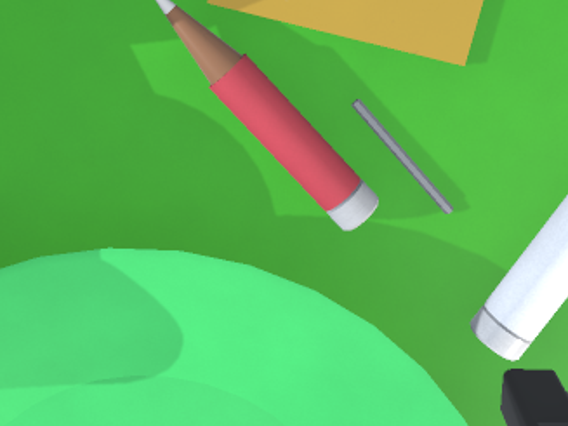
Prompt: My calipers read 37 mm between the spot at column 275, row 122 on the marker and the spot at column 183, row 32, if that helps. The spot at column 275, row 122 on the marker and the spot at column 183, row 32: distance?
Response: 37 mm

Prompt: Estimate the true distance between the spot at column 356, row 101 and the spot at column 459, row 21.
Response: 38 mm

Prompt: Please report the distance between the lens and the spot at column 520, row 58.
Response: 291 mm

